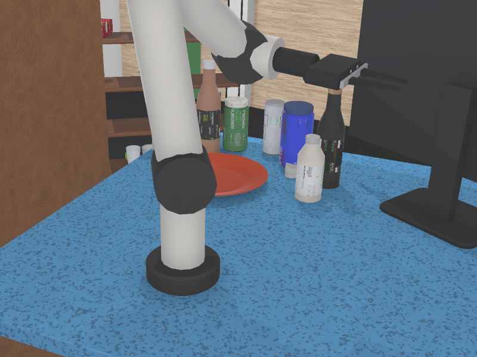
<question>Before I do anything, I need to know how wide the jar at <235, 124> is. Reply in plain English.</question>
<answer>Somewhere near 0.06 m.</answer>
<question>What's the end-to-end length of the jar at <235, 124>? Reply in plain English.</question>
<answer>Roughly 0.14 m at its longest.</answer>
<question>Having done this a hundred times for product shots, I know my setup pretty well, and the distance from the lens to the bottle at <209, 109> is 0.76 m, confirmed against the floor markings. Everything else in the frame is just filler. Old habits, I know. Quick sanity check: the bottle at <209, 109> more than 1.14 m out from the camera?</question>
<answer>nope</answer>
